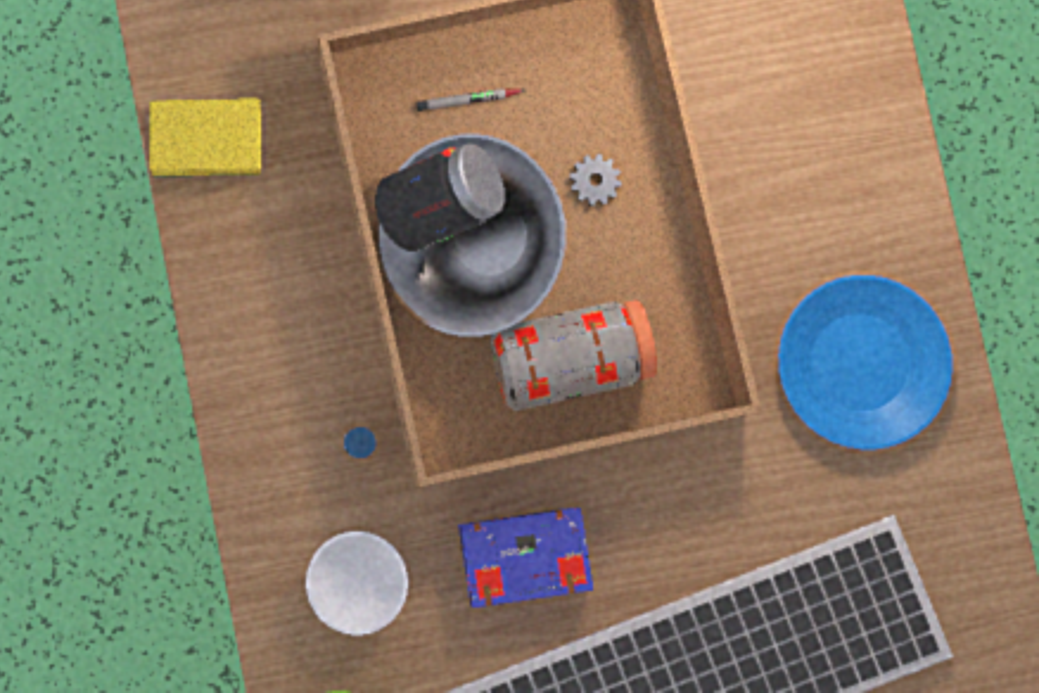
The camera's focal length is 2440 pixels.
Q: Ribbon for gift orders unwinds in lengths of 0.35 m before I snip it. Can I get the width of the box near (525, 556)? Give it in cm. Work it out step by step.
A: Depth ≈ 211.8 cm
Edges: (519, 515), (531, 597)
Size in the image = √((531 − 519)² + (597 − 515)²) = 83 px
Physical size = depth × size in the image ÷ focal length = 211.8 × 83 ÷ 2440 = 7.2 cm
